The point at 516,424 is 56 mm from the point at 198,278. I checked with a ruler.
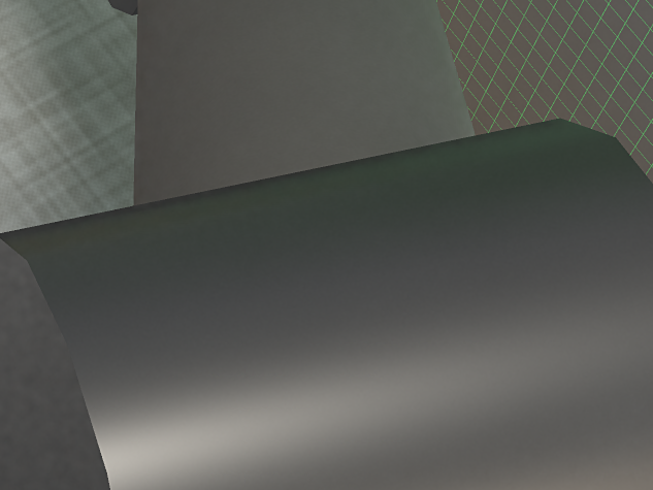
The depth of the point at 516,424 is 416 mm.
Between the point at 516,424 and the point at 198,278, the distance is 56 mm.
